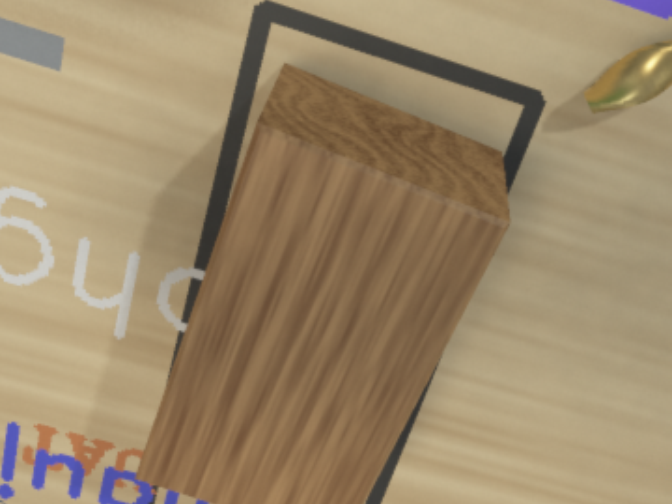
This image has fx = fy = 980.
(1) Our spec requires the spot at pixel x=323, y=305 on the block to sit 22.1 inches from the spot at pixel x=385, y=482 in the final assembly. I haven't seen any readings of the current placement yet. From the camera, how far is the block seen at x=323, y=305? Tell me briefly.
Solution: That's 6.2 inches.
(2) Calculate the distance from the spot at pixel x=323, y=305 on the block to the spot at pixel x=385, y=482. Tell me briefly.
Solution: 2.8 inches
